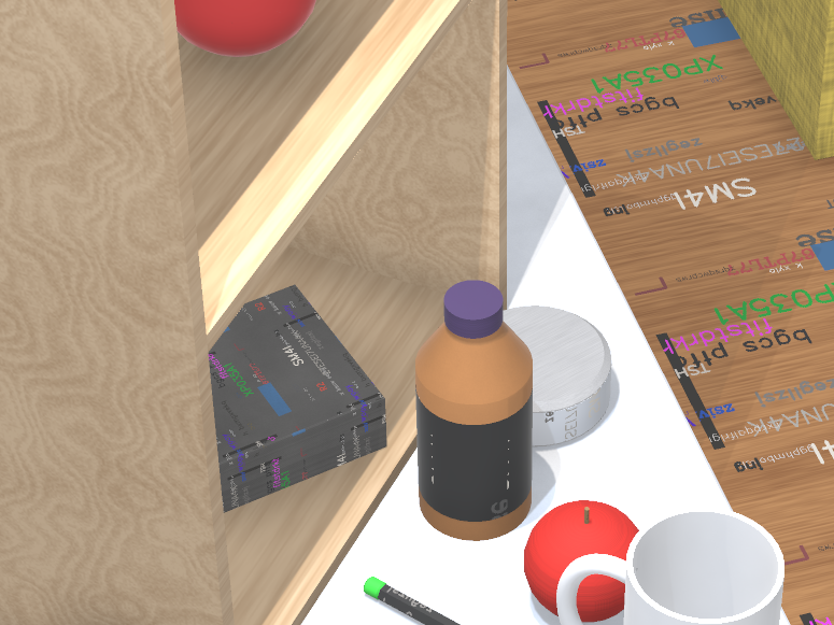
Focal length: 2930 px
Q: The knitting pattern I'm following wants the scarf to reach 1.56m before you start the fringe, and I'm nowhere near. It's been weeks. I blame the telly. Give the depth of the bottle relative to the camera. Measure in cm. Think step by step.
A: Real size: about 6.0 cm
Edge pixels: (417, 410), (532, 410)
Apparent size = 532 - 417 = 115 px
Depth = focal length * real size / apparent size = 2930 * 6.0 / 115 = 152.9 cm
